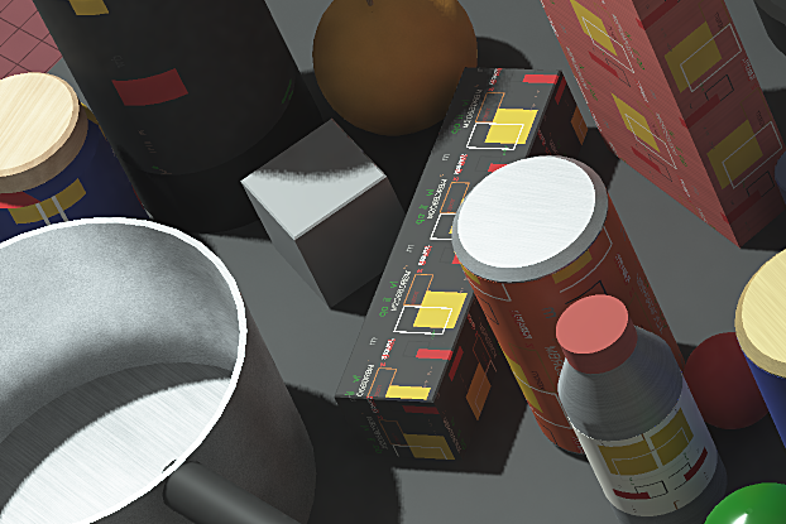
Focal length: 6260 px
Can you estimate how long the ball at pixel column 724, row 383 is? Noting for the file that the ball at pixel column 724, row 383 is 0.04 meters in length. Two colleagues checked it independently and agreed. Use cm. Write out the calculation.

Physical size: about 4.0 cm (as stated)
Answer: 4.0 cm
